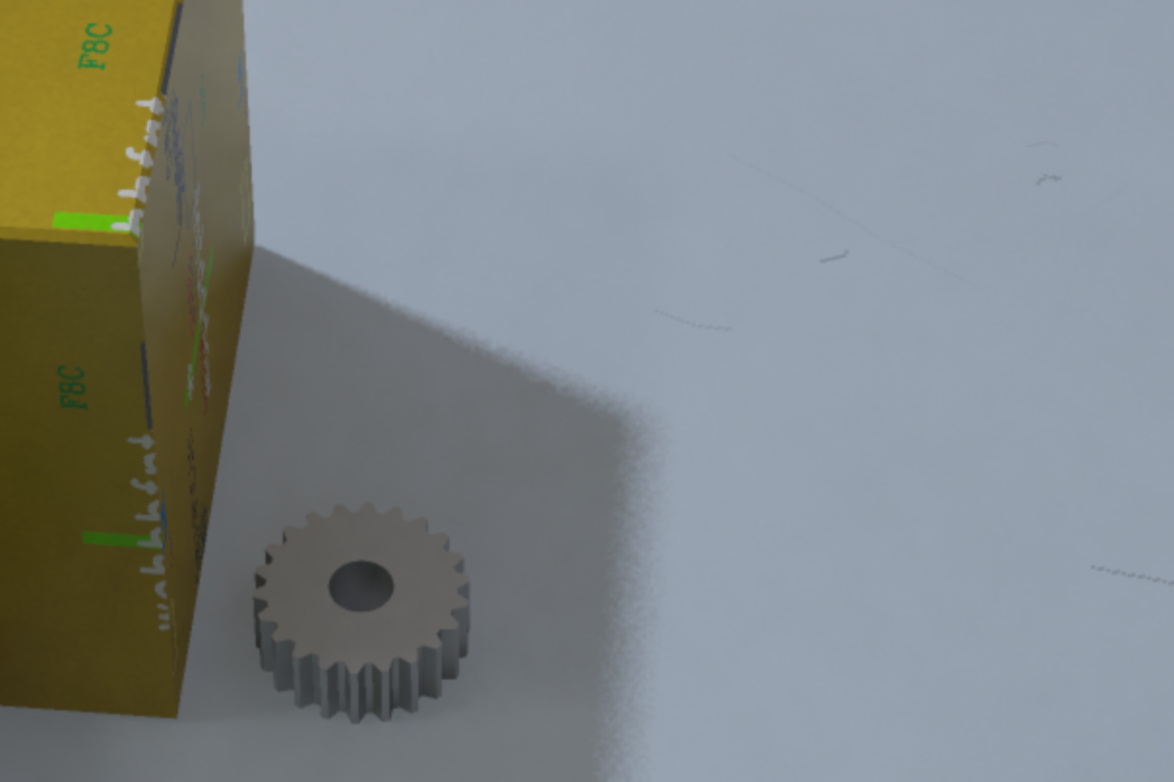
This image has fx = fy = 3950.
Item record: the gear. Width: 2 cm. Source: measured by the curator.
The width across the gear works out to 2 cm.
